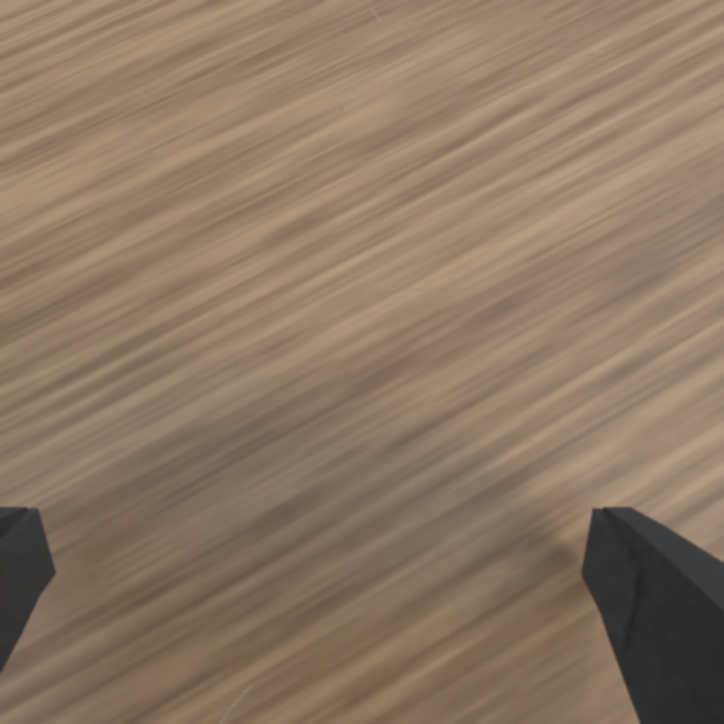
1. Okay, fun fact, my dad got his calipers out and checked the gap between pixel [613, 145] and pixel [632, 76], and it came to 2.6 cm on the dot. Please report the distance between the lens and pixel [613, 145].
15.5 cm.
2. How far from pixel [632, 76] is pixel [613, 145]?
2.6 cm.
